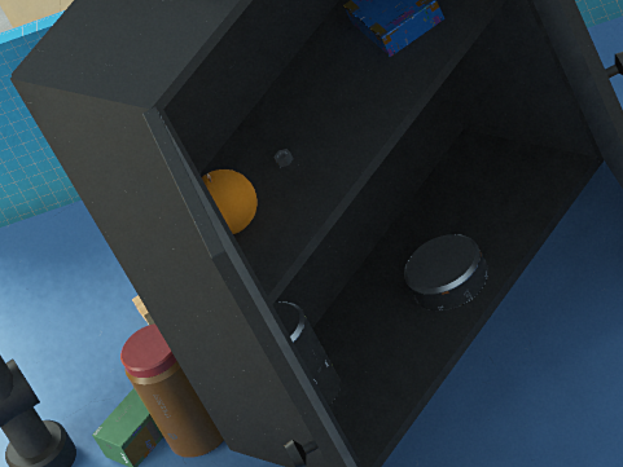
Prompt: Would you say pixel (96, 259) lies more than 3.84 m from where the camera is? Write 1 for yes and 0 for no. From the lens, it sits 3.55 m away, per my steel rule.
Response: 0

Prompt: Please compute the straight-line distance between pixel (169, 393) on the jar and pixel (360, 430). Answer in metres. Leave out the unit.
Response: 0.18

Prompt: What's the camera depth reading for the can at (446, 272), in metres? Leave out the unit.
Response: 3.27

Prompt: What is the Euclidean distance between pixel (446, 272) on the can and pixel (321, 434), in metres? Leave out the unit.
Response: 0.48

